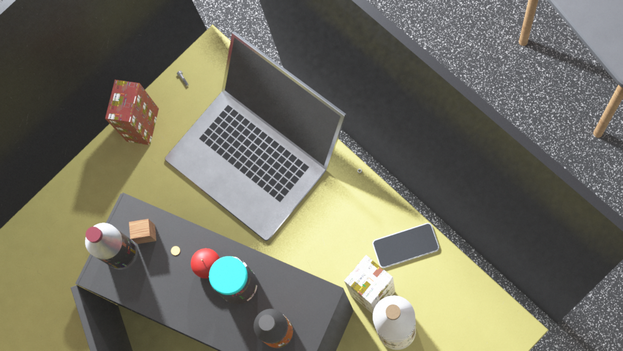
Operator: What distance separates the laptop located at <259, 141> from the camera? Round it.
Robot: 8 ft
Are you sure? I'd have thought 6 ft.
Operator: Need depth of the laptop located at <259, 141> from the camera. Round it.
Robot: 8 ft
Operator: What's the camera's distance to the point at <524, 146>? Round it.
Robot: 6 ft
